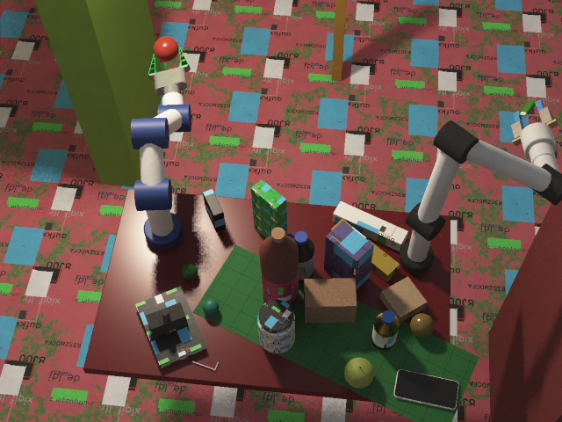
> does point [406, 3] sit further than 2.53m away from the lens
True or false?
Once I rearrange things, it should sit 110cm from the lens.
True
